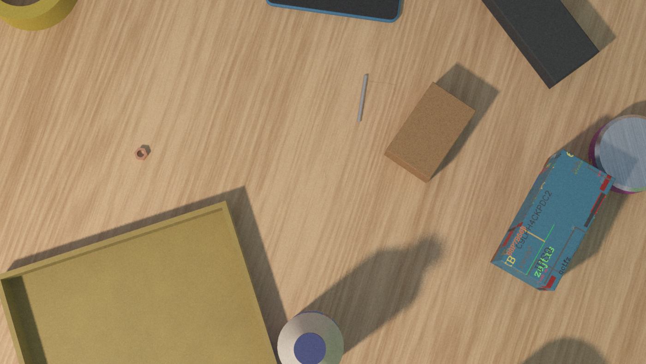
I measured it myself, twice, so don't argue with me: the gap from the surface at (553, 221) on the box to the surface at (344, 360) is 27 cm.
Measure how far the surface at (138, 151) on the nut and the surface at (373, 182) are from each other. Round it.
26 cm

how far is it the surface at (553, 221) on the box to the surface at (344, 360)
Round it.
27 cm

